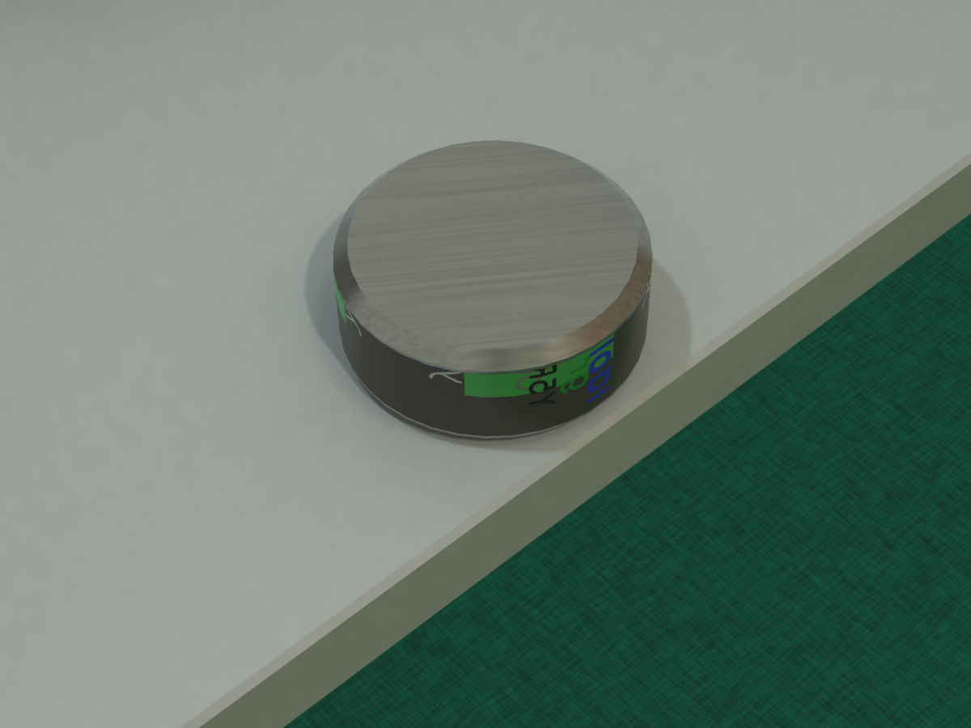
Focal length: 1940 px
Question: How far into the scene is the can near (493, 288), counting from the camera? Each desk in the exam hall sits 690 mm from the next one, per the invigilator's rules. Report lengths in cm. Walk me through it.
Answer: Actual size: about 8.2 cm
Edges: (336, 289), (650, 289)
Apparent size = 650 - 336 = 314 px
Distance = focal length * actual size / apparent size = 1940 * 8.2 / 314 = 50.7 cm
